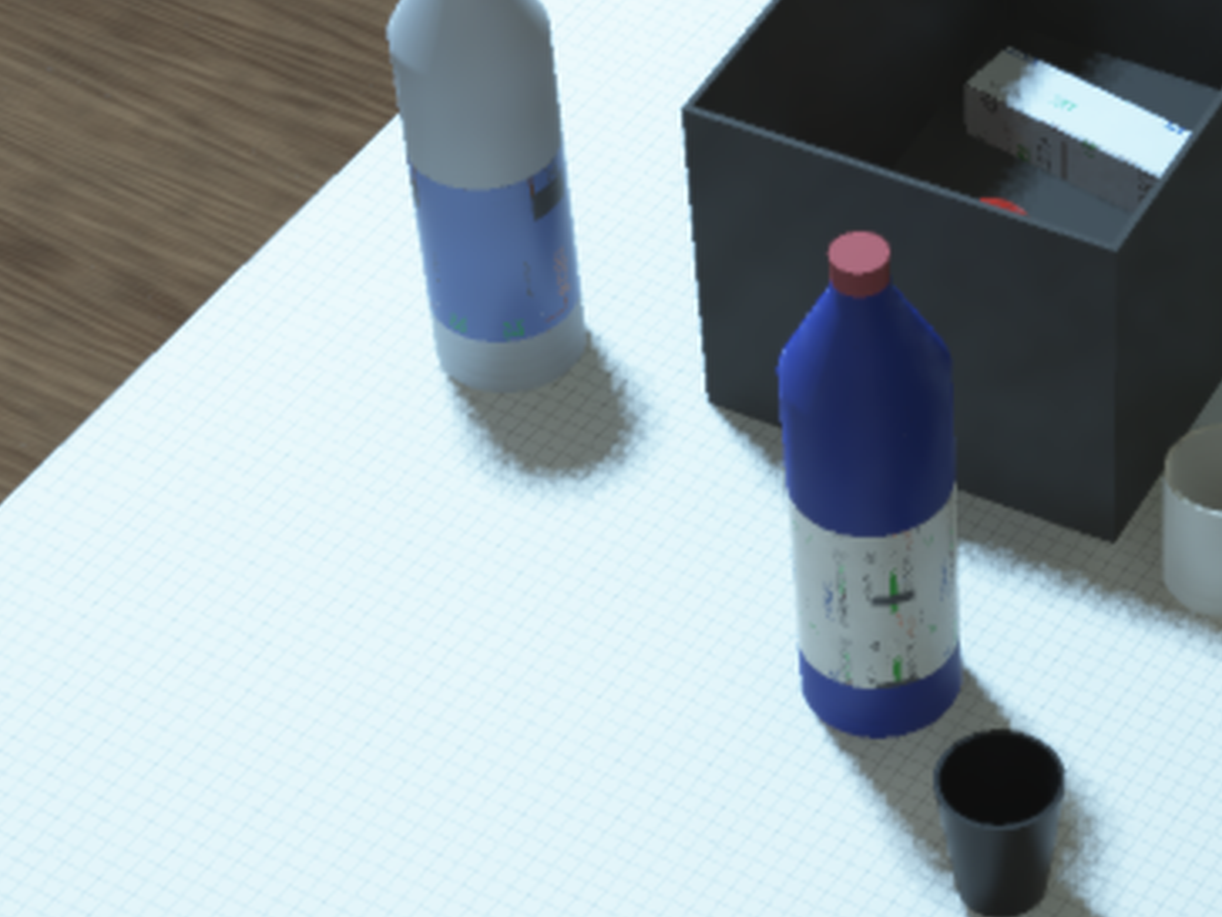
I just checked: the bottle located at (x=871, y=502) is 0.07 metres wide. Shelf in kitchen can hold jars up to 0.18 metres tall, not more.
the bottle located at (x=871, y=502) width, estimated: 0.07 metres.
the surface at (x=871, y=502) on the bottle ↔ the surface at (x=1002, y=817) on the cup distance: 0.15 metres.
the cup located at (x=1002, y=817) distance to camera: 1.91 metres.
